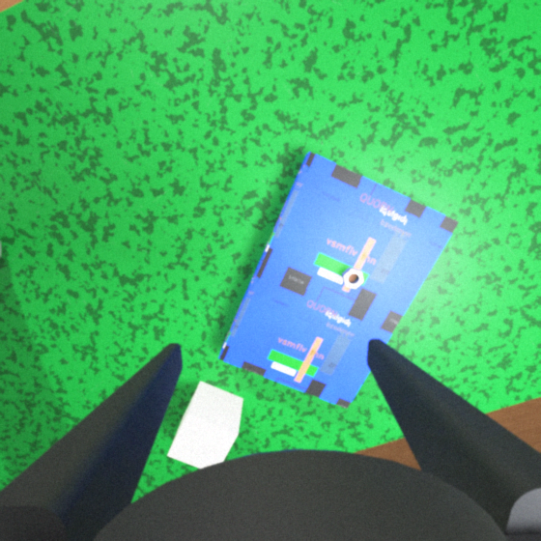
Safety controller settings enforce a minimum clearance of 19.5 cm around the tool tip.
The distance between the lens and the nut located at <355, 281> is 26.7 cm.
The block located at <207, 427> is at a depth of 28.4 cm.
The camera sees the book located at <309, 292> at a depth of 27.4 cm.
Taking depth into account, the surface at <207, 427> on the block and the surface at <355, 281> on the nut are 20.1 cm apart.
